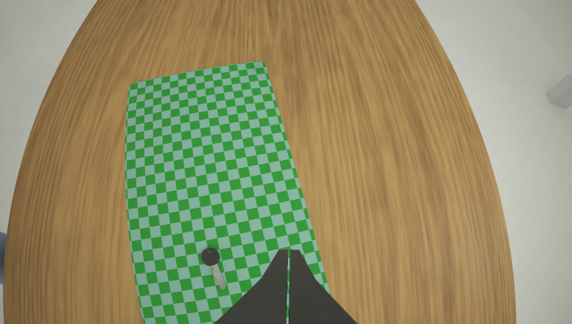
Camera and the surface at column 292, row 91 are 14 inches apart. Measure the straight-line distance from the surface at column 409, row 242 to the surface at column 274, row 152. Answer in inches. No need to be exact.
8 inches
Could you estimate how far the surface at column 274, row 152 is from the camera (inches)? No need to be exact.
12 inches
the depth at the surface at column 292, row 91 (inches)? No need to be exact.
14 inches
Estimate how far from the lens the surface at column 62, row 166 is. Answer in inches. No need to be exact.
11 inches
